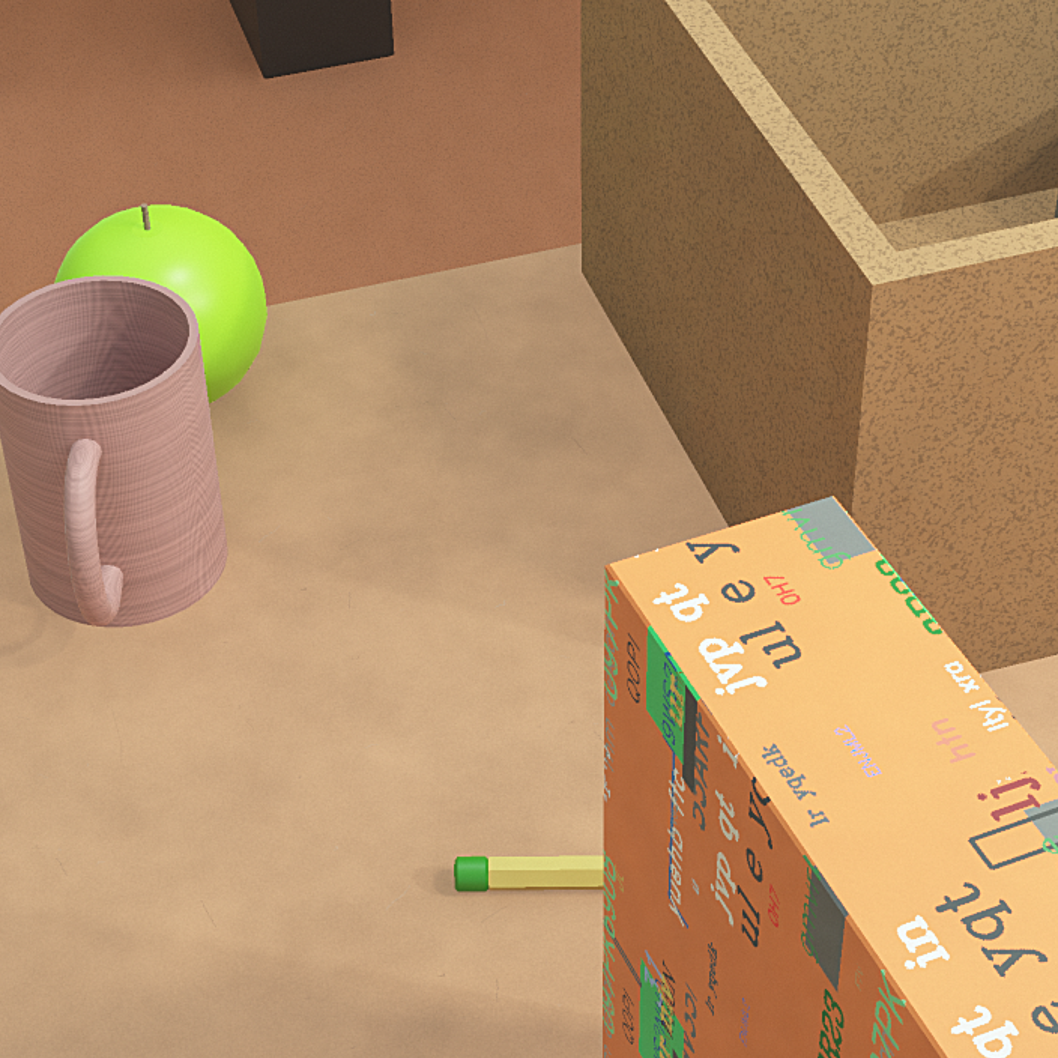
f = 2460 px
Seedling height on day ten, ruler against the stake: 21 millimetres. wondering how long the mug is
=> 120 millimetres
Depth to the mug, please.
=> 798 millimetres
